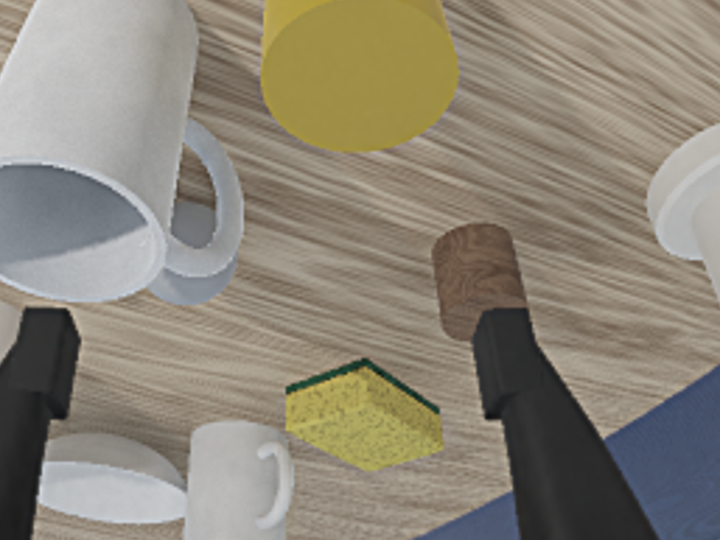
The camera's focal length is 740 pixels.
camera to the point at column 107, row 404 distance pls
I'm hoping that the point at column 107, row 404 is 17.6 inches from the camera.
approximately 20.2 inches
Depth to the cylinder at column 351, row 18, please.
approximately 6.9 inches
